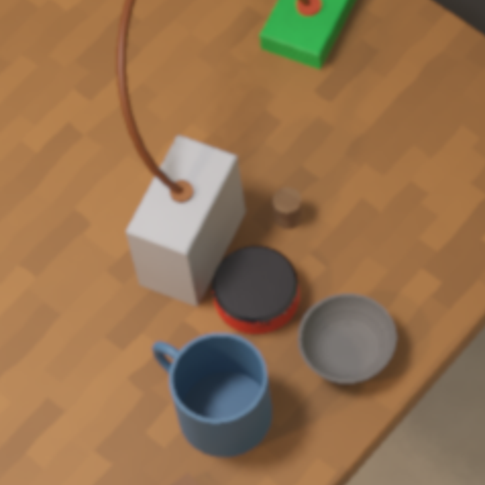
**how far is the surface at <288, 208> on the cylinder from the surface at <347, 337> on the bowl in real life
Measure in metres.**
0.14 m

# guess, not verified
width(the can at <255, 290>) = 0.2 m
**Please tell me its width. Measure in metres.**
0.08 m

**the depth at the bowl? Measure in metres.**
2.16 m

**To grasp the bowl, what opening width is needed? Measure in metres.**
0.09 m

